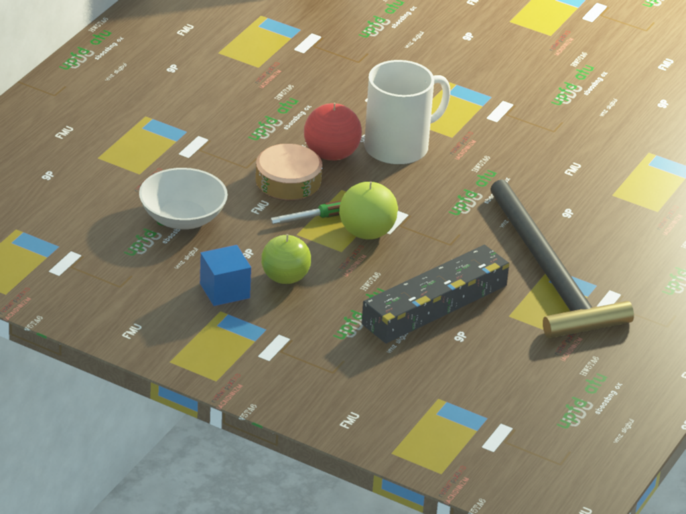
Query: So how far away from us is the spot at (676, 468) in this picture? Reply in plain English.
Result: Estimated at 4.56 meters.
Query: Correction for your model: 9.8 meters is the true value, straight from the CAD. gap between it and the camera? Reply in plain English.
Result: You said it's 9.8 meters.
